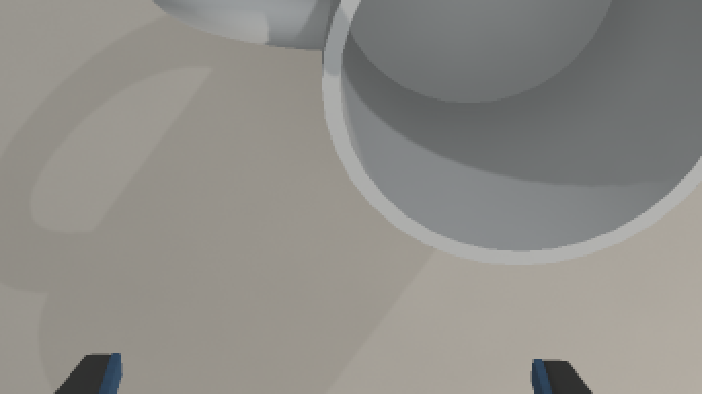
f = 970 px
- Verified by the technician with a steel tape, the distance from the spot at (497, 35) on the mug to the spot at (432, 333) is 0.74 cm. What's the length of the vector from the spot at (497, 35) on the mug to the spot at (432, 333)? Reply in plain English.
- That 0.74 cm doesn't fit this picture. I'd estimate 9.3 cm.
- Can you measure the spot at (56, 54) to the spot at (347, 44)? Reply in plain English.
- 7.7 cm
